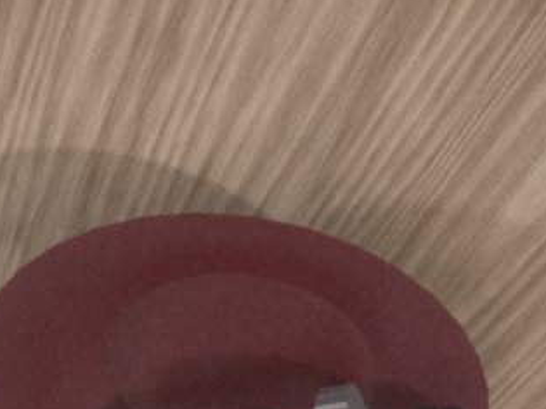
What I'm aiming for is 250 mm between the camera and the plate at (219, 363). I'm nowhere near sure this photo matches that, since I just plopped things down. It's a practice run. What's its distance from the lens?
265 mm, roughly.
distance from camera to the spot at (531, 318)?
245 mm or so.
